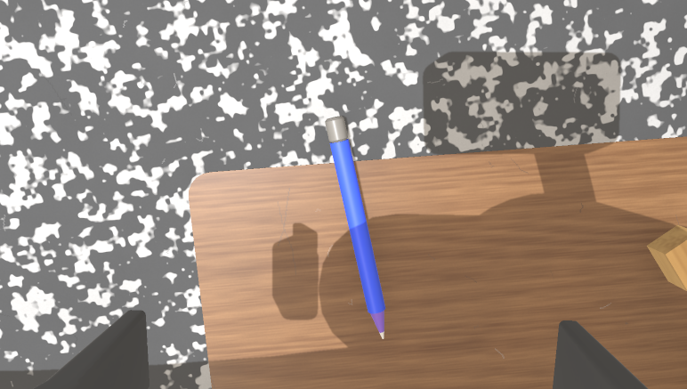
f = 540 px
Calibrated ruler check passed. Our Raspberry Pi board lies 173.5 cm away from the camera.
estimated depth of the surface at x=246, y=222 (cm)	24
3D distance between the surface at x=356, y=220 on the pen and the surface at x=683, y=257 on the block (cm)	14.7
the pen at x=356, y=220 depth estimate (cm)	23.4
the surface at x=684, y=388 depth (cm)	26.6
